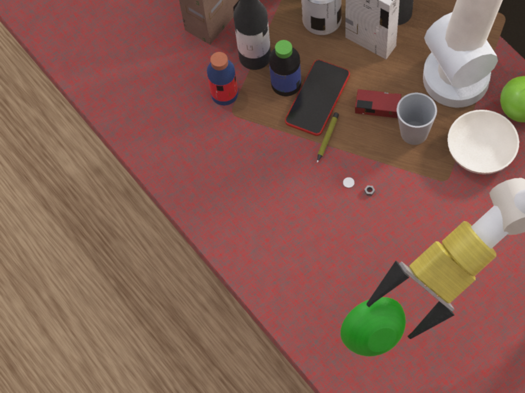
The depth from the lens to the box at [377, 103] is 2.29 metres.
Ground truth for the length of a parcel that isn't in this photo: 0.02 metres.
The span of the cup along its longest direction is 0.09 metres.
